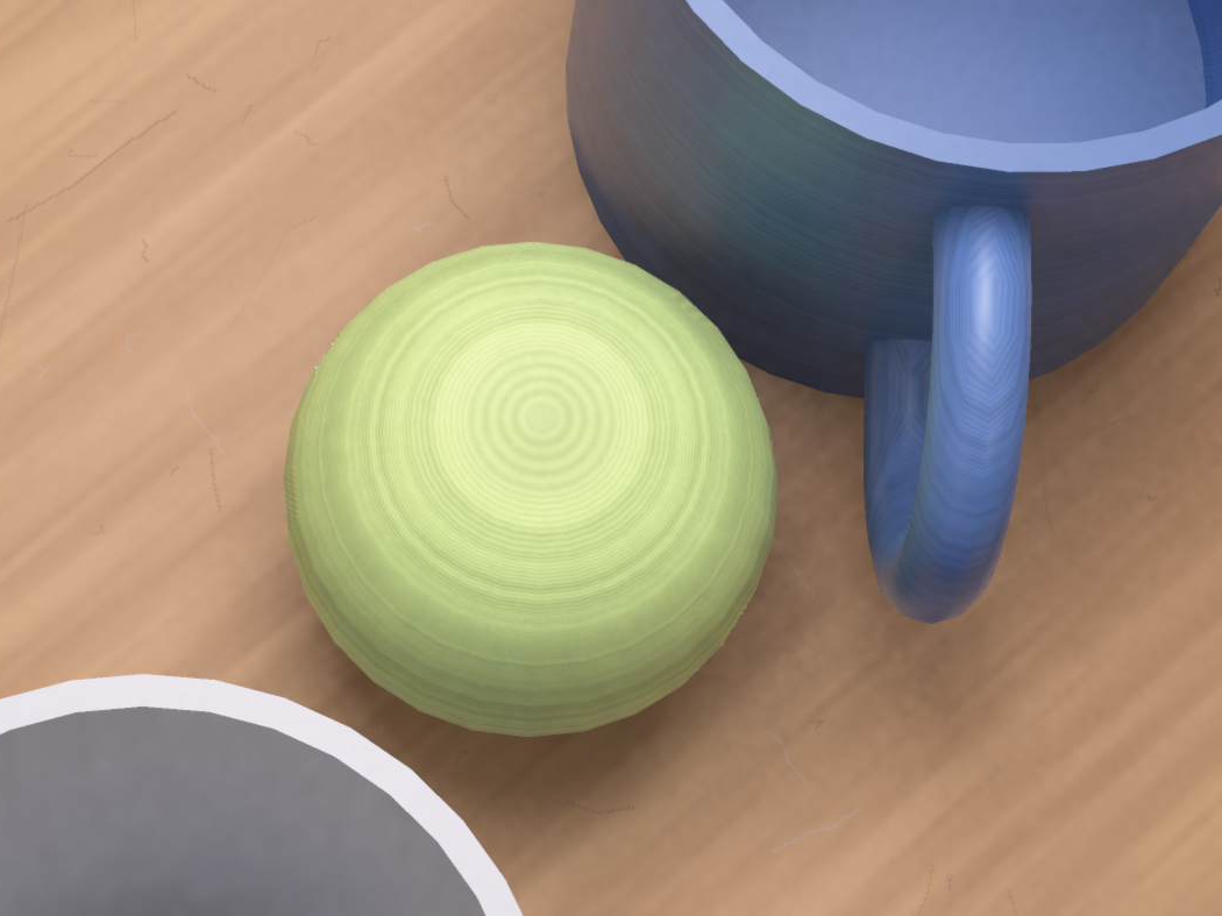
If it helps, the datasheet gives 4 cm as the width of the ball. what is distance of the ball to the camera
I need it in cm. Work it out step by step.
Actual span = 4.0 cm (given)
Endpoints: (356, 315), (704, 663)
Apparent span = √((704 - 356)² + (663 - 315)²) = 492 px
Focal length ≈ 2980 px
Distance from the camera = focal length · actual span / apparent span = 2980 · 4.0 / 492 = 24.2 cm
